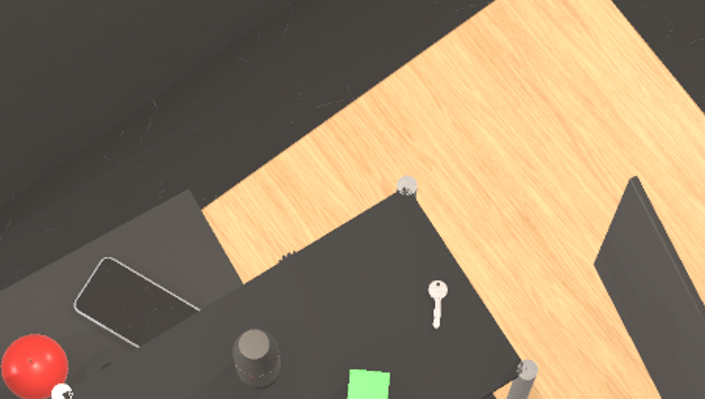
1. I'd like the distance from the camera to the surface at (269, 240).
2.79 metres
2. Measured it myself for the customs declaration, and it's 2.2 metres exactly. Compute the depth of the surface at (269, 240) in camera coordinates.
2.2 metres
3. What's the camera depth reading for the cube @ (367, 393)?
1.88 metres
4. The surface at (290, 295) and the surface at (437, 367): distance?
0.13 metres
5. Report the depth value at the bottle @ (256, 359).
1.82 metres
